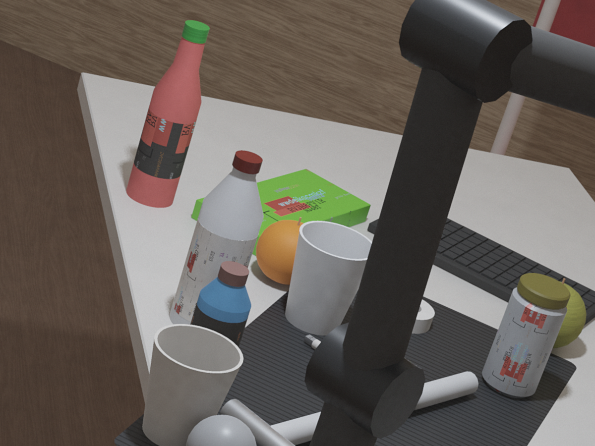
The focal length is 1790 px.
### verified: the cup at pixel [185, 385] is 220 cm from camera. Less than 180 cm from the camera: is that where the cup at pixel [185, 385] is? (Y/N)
N

